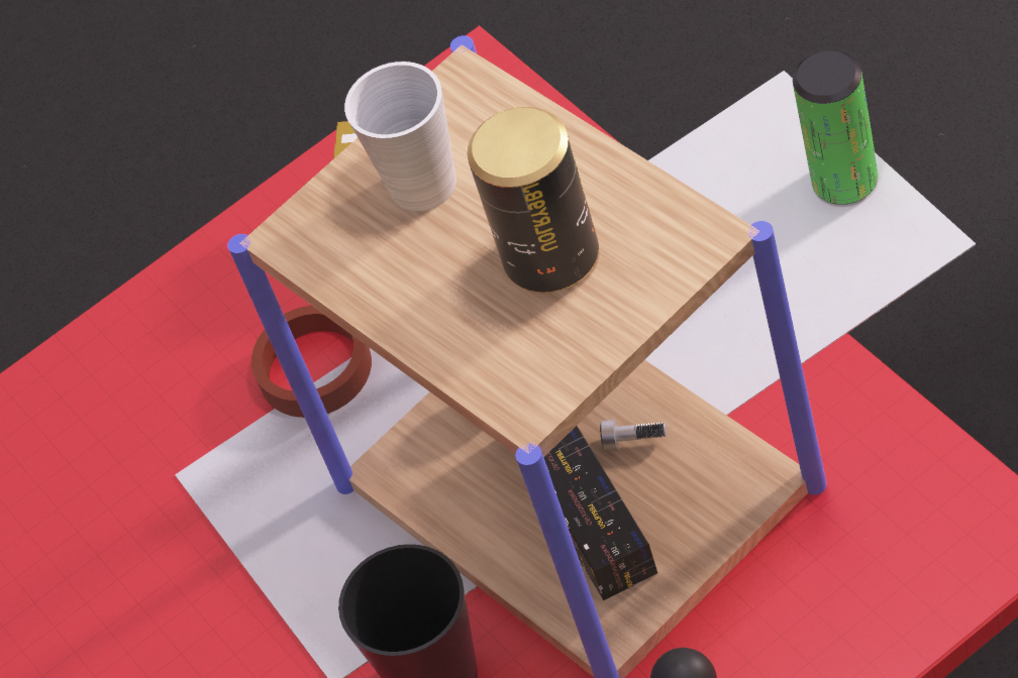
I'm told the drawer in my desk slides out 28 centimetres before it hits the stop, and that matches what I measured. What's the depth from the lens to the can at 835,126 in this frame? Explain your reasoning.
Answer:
Real span: about 5.2 cm
Edges: (801, 133), (868, 122)
Apparent span = sqrt((868 - 801)^2 + (133 - 122)^2) = 68 px
Focal length: about 2910 px
Distance from the camera = focal length * real span / apparent span = 2910 * 5.2 / 68 = 222.5 cm
